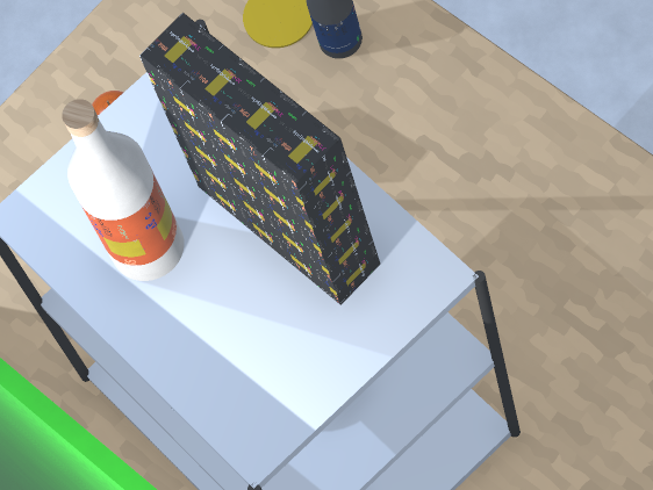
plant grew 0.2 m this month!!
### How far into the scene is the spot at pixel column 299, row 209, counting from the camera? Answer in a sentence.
Measured from the camera, the spot at pixel column 299, row 209 is 2.32 m away.

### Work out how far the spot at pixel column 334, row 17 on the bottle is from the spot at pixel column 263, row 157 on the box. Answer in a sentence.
The vector from the spot at pixel column 334, row 17 on the bottle to the spot at pixel column 263, row 157 on the box has a length of 0.81 m.

